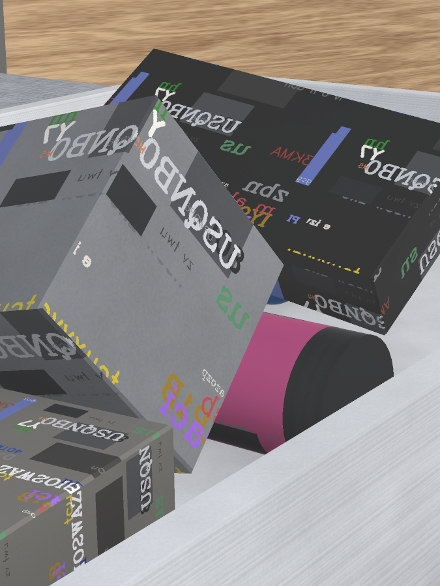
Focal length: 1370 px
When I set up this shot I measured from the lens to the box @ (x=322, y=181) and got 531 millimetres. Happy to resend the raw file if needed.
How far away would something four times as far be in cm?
212.4

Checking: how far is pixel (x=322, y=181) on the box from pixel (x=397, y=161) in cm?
3

